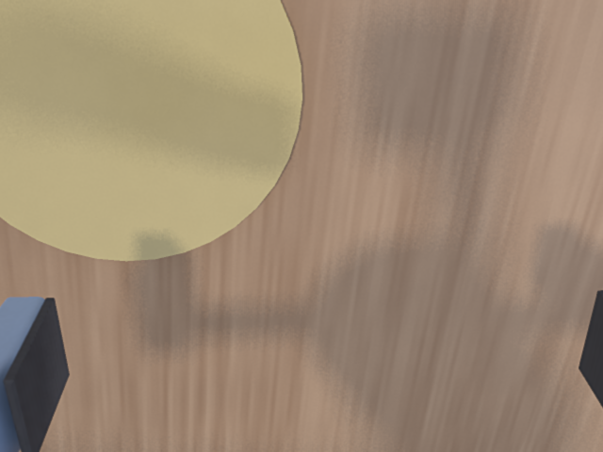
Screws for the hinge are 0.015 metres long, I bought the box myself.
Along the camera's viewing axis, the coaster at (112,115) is 0.187 metres out.
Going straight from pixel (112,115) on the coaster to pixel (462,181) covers 0.104 metres.
